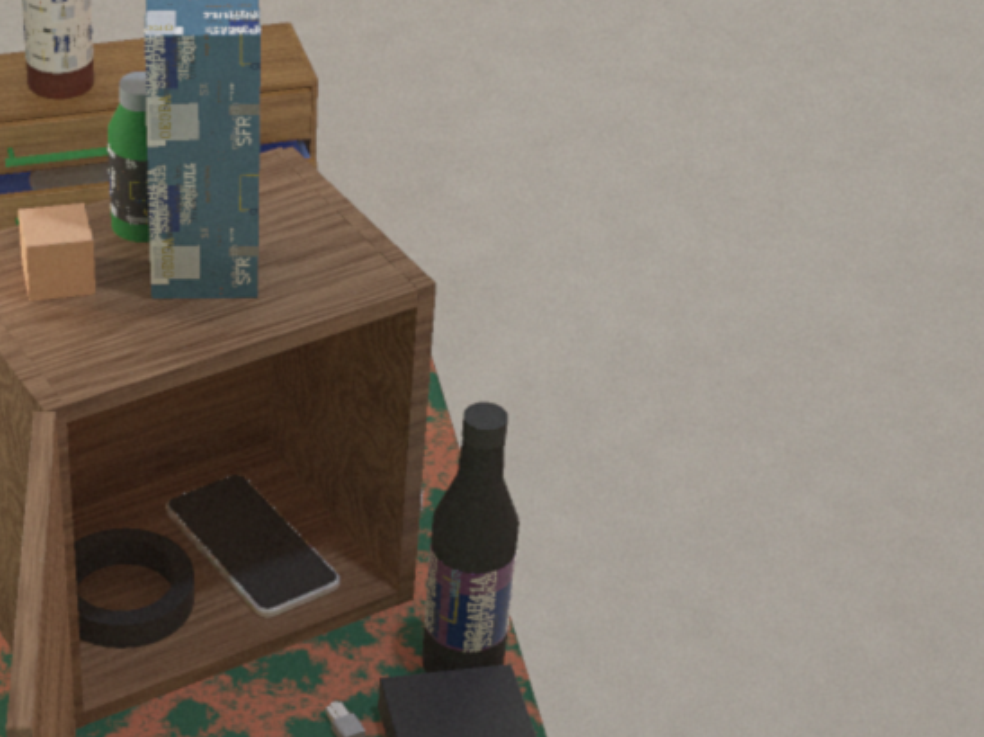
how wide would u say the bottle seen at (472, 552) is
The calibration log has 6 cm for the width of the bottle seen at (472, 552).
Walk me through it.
Actual span = 6.0 cm (your figure)
So the width is 6.0 cm.
